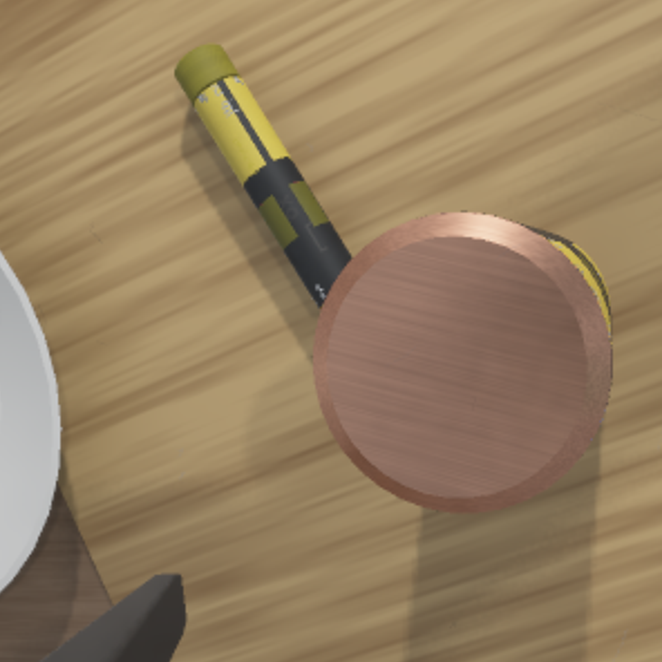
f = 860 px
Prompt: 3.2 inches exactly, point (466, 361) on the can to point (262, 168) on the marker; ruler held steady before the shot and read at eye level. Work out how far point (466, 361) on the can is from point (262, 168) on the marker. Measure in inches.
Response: 3.2

